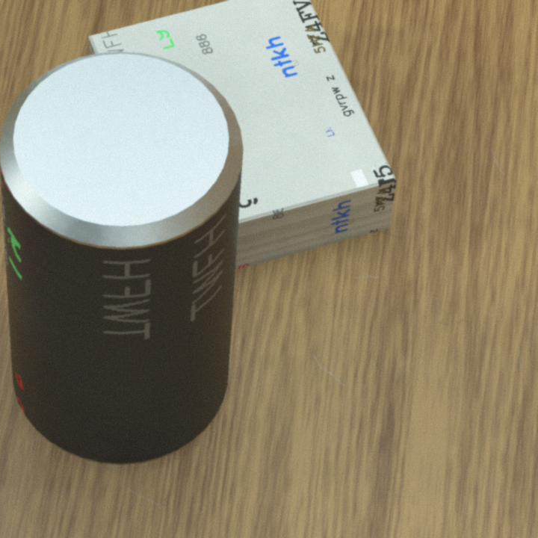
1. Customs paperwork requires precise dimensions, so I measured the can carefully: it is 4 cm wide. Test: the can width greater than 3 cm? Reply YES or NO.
YES
